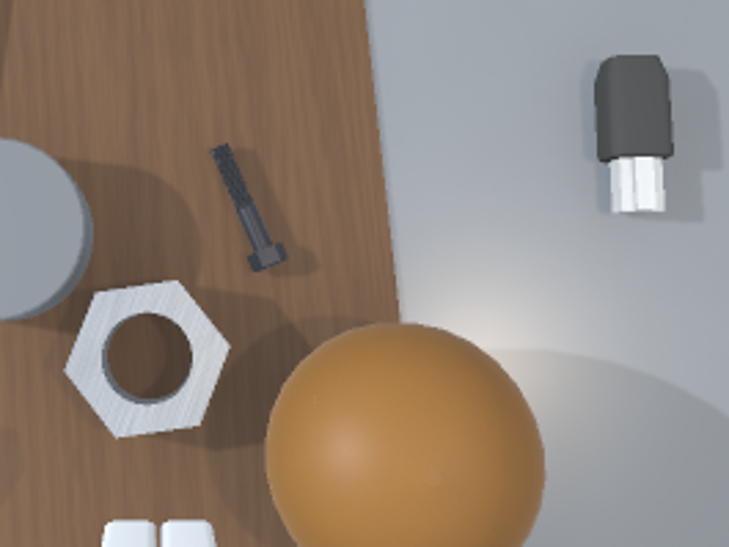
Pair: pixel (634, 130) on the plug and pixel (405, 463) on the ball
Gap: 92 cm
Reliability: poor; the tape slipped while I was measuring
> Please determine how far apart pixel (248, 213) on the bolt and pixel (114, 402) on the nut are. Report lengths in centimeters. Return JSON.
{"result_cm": 6.5}
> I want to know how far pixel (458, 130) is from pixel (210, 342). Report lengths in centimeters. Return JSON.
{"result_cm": 9.7}
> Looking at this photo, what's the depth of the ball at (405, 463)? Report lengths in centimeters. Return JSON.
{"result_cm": 23.3}
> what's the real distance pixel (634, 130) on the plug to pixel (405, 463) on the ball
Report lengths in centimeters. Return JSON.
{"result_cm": 12.4}
